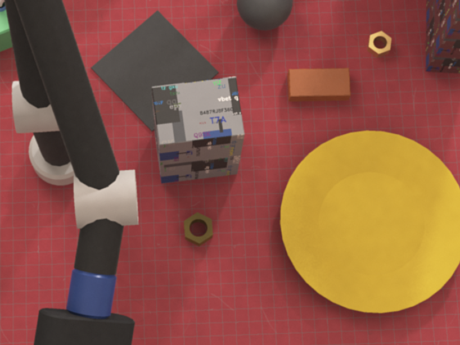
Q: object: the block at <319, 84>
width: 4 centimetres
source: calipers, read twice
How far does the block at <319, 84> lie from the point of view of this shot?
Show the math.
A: Real span = 4.0 cm, as given
Edge pixels: (318, 68), (319, 100)
Span in the image = √((319 - 318)² + (100 - 68)²) = 32 px
Focal length ≈ 1200 px
Depth = focal length × real span / span in the image = 1200 × 4.0 / 32 = 150.0 cm
